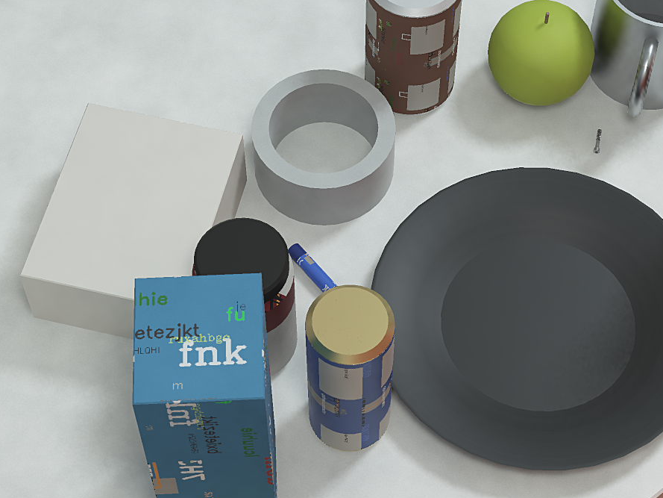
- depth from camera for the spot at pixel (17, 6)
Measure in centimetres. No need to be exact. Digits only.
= 126
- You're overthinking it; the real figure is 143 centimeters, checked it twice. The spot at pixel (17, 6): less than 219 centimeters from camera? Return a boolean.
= true
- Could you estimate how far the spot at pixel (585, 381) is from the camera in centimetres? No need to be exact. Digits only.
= 124
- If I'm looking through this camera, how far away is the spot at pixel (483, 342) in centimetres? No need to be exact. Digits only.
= 126
